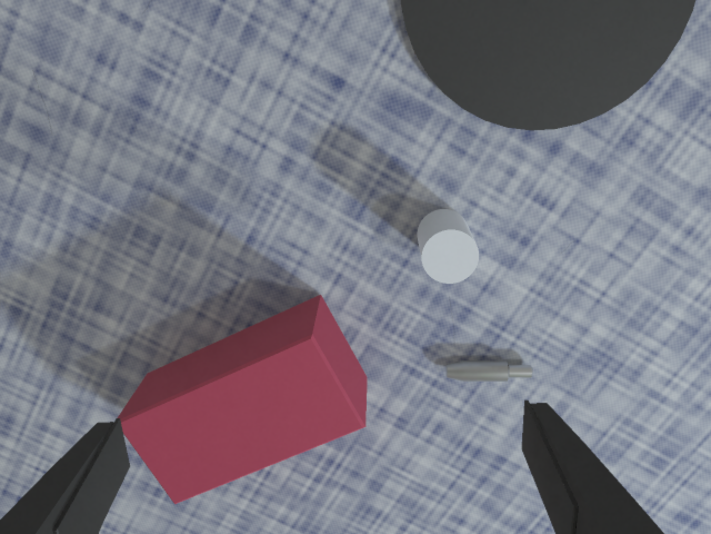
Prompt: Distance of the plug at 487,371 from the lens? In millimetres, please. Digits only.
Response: 268

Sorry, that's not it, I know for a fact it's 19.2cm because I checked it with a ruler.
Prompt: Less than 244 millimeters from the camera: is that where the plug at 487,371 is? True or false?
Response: True

